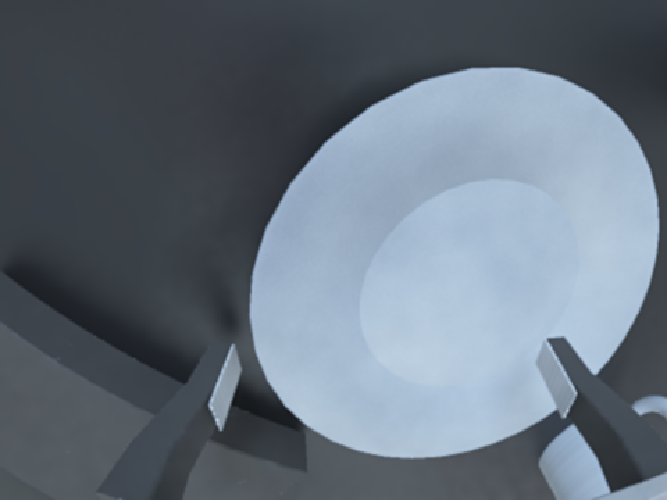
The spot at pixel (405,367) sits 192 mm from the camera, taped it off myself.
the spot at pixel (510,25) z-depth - 126 mm
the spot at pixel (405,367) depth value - 192 mm
